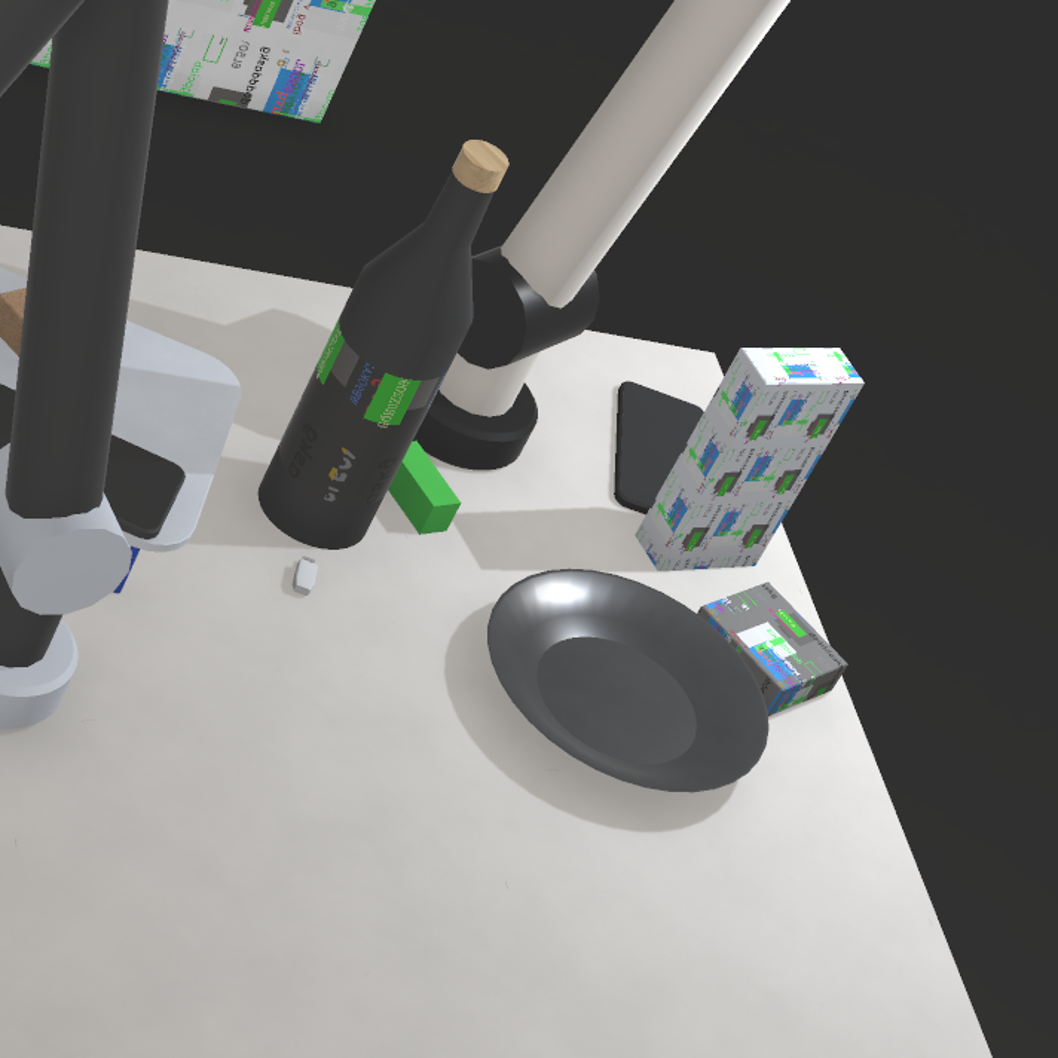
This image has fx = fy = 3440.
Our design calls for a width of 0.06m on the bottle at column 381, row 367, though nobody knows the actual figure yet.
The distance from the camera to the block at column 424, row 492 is 2.28m.
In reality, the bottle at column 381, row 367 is 0.07m wide.
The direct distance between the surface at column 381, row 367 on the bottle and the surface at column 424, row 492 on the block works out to 0.16m.
